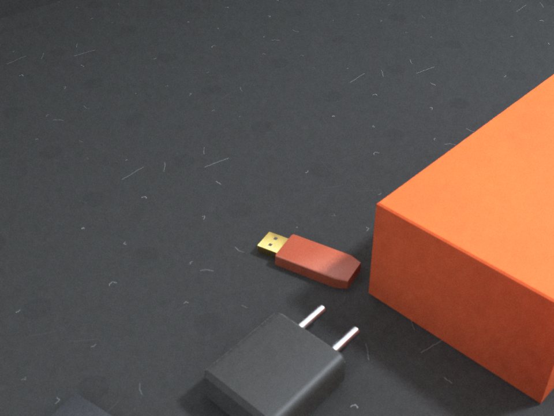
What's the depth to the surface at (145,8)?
59.9 cm
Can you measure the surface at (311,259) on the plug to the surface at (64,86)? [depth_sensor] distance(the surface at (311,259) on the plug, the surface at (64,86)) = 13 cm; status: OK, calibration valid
13 cm
